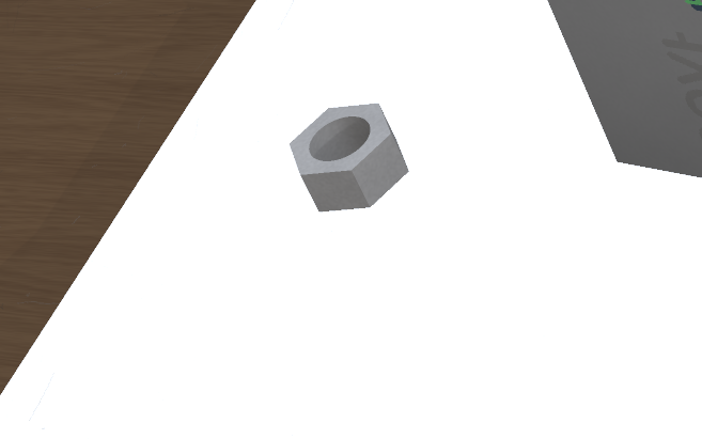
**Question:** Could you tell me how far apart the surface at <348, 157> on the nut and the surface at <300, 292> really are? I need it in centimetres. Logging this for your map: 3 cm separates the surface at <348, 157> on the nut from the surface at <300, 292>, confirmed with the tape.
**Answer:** 3 centimetres

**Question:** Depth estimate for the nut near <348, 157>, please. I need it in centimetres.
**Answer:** ~67.1 centimetres

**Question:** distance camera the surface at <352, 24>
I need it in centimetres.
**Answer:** ~72.6 centimetres

